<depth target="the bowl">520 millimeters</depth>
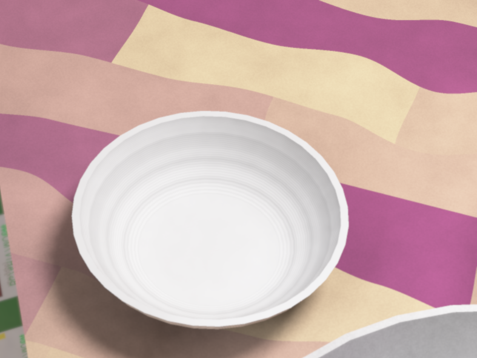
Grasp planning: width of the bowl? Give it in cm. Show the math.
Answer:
Depth ≈ 52.0 cm (as stated)
Edges: (72, 219), (348, 219)
Size in pixels = 348 − 72 = 276 px
Focal length ≈ 1280 px
Actual size = depth × size in pixels ÷ focal length = 52.0 × 276 ÷ 1280 = 11.2 cm
